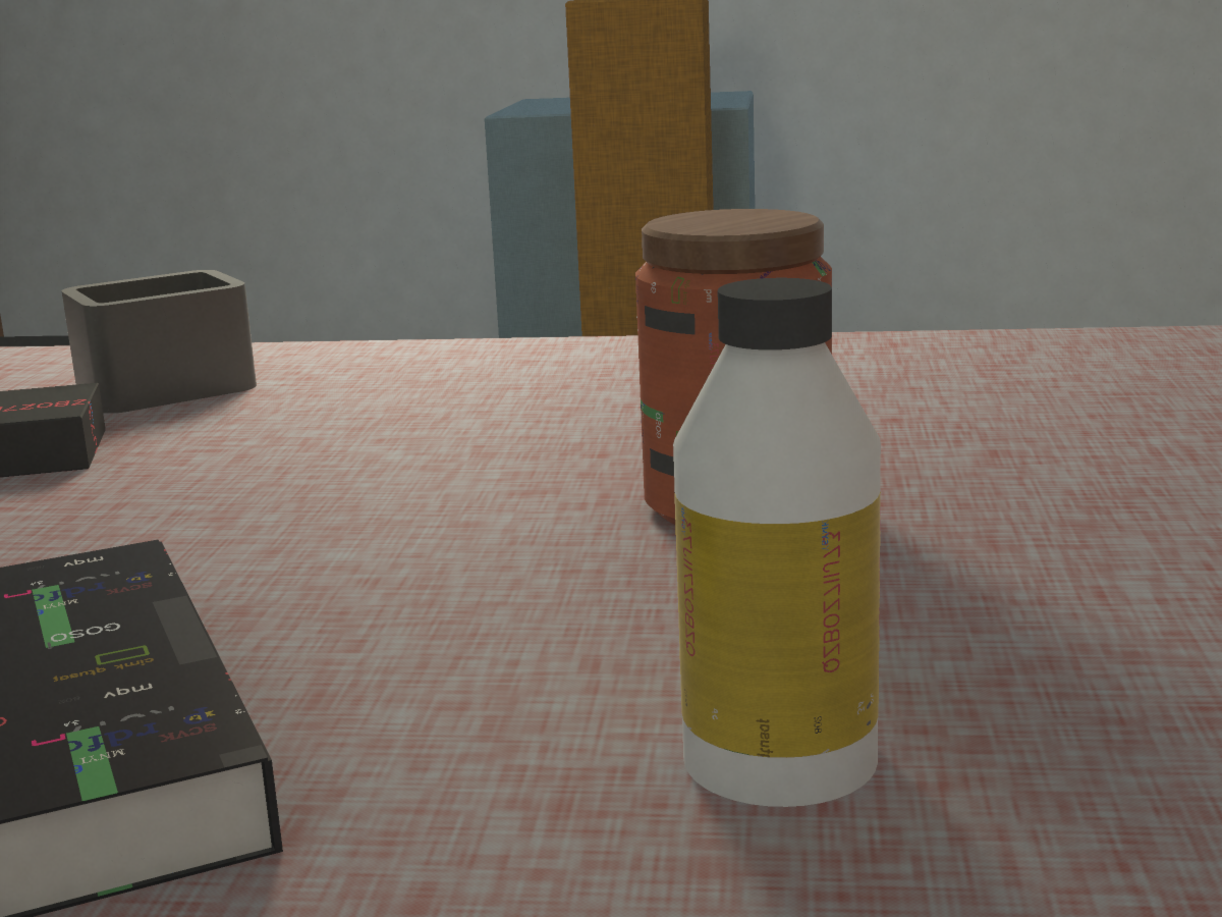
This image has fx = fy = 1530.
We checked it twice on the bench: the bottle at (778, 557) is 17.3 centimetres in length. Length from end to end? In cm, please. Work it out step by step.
Physical size = 17.3 cm (your figure)
No estimate is needed, so the answer is 17.3 cm.
